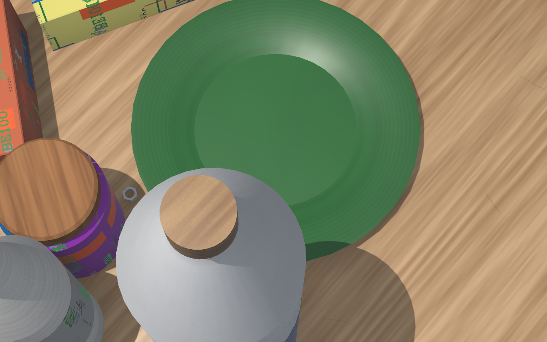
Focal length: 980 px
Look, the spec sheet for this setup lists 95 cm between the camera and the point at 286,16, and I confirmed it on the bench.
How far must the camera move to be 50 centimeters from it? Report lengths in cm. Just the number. 45
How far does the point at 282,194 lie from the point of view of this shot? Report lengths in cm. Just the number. 90.5
